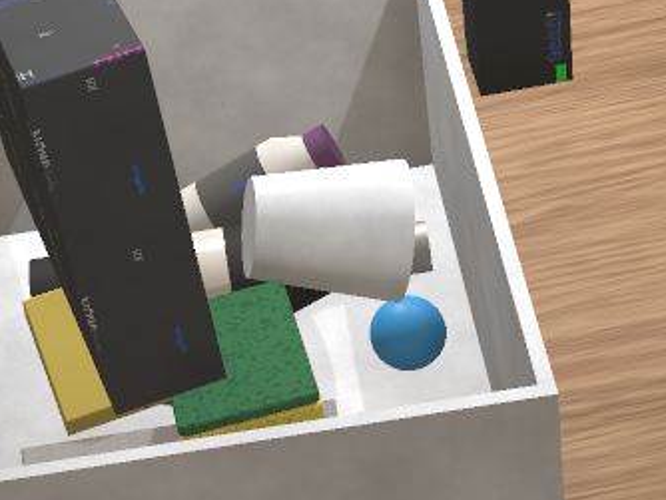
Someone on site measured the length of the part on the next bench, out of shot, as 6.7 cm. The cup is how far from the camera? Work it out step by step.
Physical span: about 8.8 cm
Endpoints: (242, 231), (413, 231)
Apparent span = 413 - 242 = 171 px
Focal length: about 2120 px
Depth = focal length * physical span / apparent span = 2120 * 8.8 / 171 = 109.1 cm
